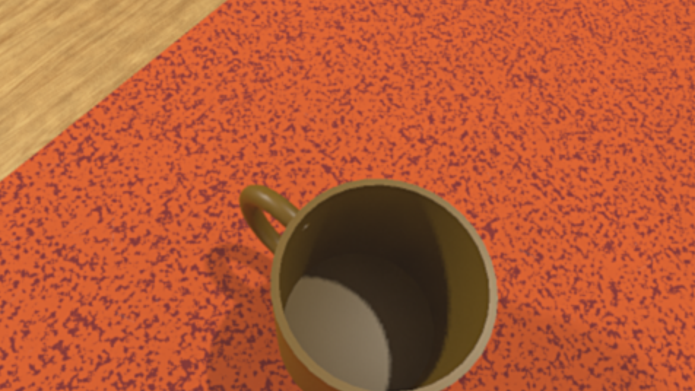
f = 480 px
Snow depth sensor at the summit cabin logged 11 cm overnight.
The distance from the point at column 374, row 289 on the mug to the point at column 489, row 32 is 22.9 cm.
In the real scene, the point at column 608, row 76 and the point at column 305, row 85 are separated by 23 cm, point to point.
